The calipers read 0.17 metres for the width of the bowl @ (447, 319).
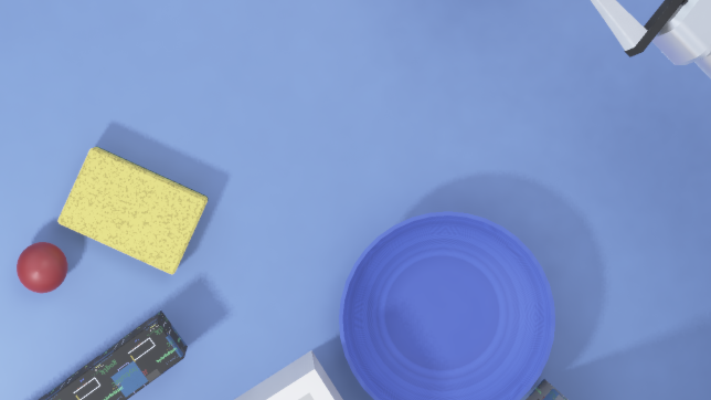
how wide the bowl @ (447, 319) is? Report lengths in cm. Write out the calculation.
Actual size = 17.0 cm (as stated)
Answer: 17.0 cm
